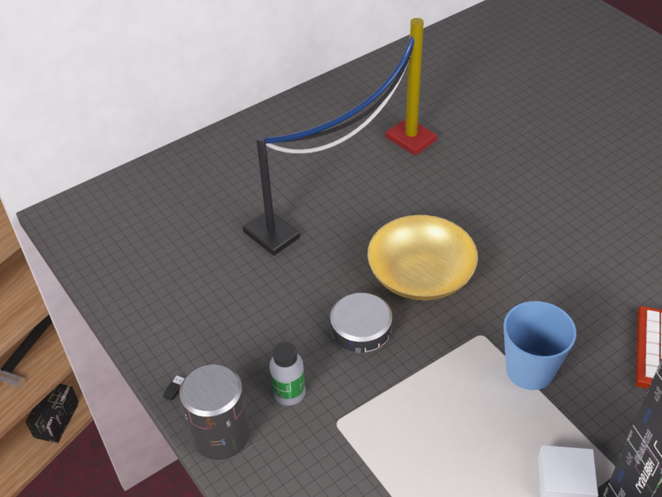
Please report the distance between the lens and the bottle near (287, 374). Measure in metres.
1.109 m.
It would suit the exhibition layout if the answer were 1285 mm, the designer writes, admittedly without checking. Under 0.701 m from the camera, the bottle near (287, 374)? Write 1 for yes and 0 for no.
0
